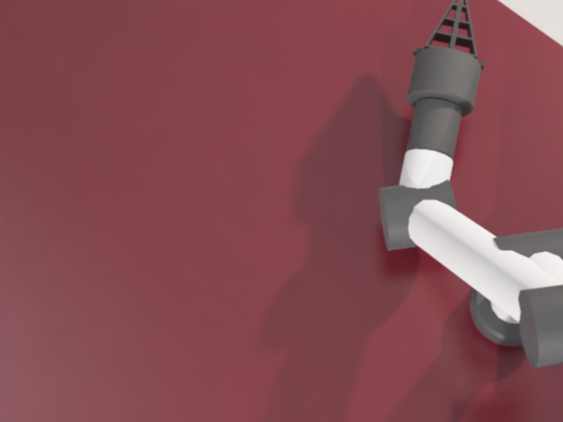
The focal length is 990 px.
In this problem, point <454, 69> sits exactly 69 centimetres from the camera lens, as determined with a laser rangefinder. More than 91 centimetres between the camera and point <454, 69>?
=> no
